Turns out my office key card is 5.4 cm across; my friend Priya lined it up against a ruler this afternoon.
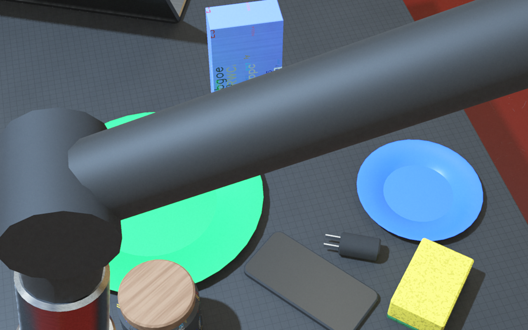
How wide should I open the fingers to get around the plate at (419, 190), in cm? 15.3 centimetres
